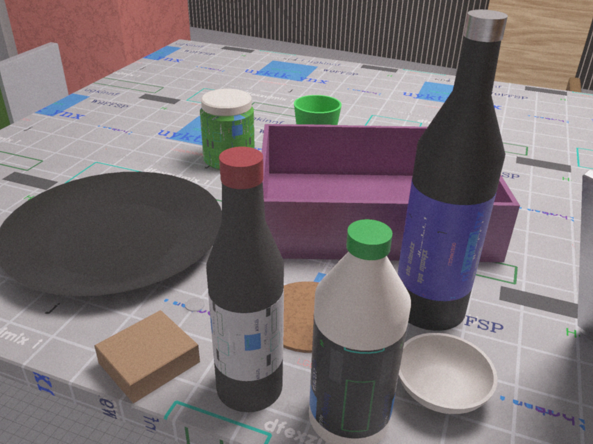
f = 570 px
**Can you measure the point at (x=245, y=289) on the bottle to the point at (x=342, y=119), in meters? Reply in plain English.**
The distance from the point at (x=245, y=289) on the bottle to the point at (x=342, y=119) is 0.659 metres.

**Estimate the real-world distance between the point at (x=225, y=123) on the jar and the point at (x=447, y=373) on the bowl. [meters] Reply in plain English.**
Measured point to point, the point at (x=225, y=123) on the jar and the point at (x=447, y=373) on the bowl are 0.459 metres apart.

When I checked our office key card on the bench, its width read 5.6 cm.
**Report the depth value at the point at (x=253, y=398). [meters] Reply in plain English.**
The distance from the camera to the point at (x=253, y=398) is 0.48 metres.

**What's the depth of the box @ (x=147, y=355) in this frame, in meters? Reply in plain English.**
The camera is separated from the box @ (x=147, y=355) by 0.508 metres.

